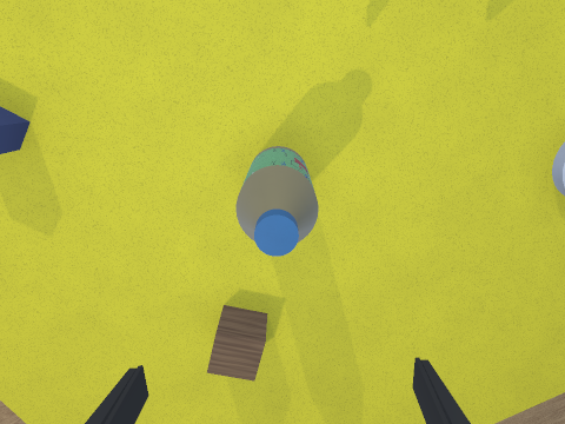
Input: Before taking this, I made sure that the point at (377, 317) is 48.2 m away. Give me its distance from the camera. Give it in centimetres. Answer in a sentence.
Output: 48.2 m can't be right. It looks like about 48.2 centimeters.
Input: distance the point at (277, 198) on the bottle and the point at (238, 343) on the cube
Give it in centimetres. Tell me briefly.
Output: Around 23.1 centimeters, point to point.
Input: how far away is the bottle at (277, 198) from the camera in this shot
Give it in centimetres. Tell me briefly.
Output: Depth: 26.6 centimeters.
